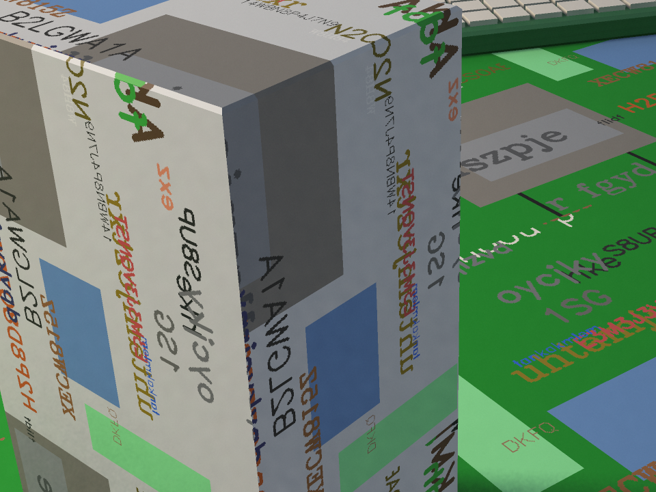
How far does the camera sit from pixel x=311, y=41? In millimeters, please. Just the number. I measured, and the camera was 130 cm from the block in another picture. 216
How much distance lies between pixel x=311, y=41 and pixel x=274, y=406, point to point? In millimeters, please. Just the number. 69
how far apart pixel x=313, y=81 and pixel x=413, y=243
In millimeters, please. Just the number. 52
